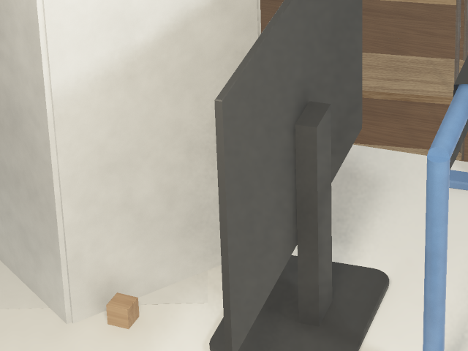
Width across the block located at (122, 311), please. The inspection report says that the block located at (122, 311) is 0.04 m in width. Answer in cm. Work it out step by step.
Real span ≈ 4.0 cm, as given
So the width is 4.0 cm.
